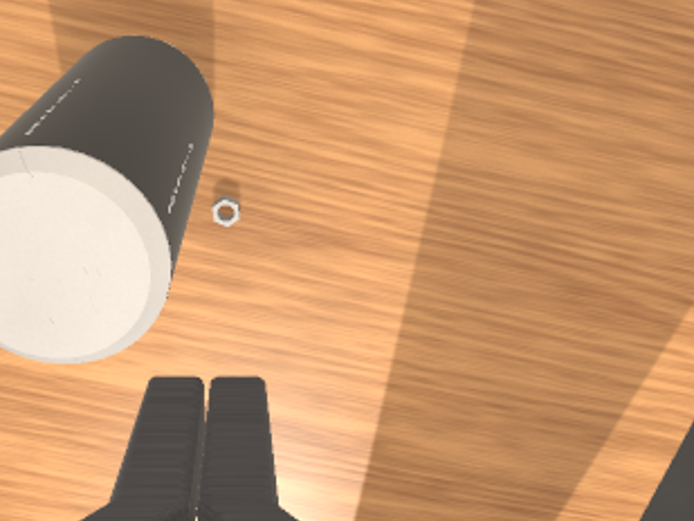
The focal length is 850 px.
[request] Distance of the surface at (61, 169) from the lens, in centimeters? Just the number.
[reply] 17
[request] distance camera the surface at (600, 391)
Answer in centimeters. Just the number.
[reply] 36
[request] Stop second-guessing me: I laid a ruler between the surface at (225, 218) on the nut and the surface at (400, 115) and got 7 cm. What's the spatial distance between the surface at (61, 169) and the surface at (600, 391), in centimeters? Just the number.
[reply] 25
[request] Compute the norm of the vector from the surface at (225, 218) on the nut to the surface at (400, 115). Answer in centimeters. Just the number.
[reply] 7
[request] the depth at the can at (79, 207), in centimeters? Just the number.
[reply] 16
